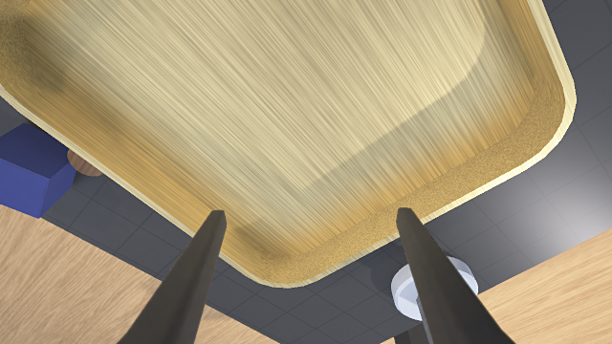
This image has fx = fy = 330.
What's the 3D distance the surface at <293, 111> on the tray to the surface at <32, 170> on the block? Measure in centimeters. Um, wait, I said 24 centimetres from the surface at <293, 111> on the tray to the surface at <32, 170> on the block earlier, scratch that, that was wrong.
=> 19.8 centimetres
